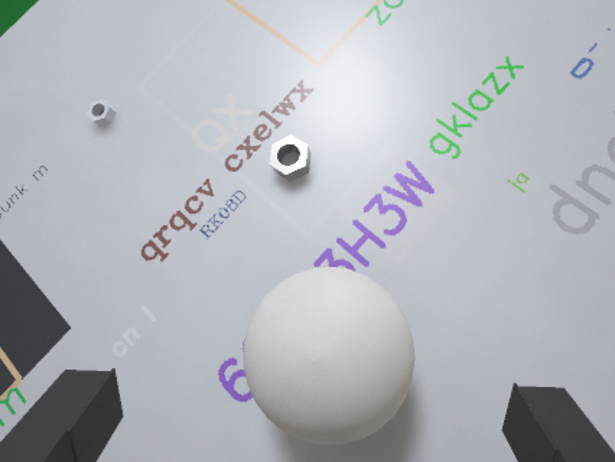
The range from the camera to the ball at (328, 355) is 128 millimeters.
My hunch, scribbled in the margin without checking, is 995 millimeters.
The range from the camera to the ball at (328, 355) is 128 millimeters.
